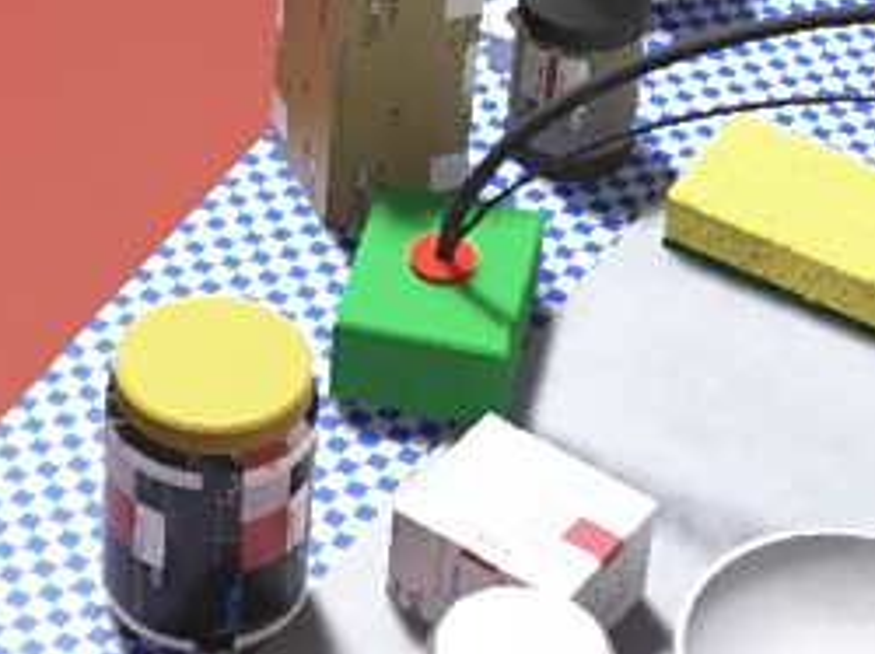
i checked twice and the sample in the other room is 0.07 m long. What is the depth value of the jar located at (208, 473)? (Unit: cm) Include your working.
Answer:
Physical size: about 13.5 cm
Edges: (198, 649), (218, 297)
Size in pixels = sqrt((218 - 198)^2 + (649 - 297)^2) = 353 px
Focal length: about 3470 px
Distance = focal length * physical size / size in pixels = 3470 * 13.5 / 353 = 132.7 cm
